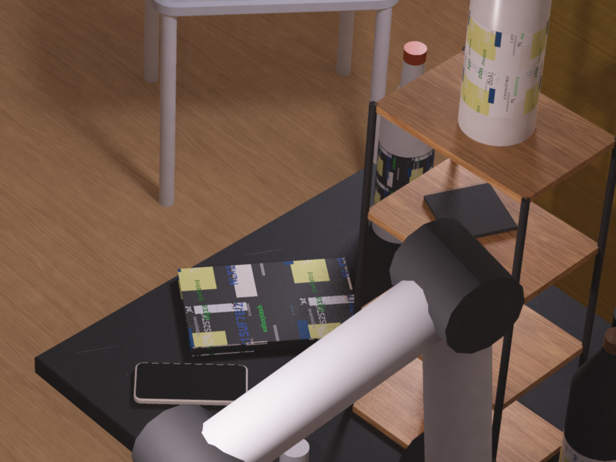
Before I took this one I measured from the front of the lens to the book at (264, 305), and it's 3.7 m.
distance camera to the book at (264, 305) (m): 3.7
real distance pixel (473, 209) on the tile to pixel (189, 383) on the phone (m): 0.51
